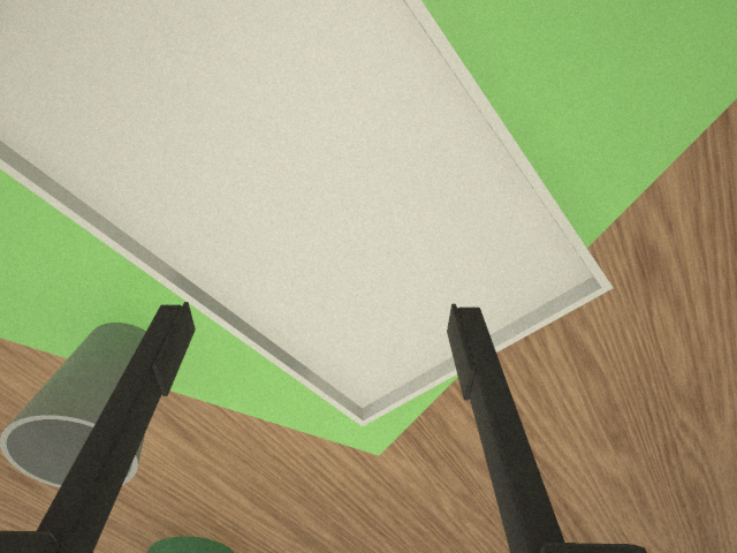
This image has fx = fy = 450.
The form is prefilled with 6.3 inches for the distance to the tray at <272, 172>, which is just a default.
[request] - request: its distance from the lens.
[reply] 8.6 inches.
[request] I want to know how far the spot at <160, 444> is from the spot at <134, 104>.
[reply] 10.2 inches.
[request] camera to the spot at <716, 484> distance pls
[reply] 16.6 inches.
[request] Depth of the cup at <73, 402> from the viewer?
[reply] 8.2 inches.
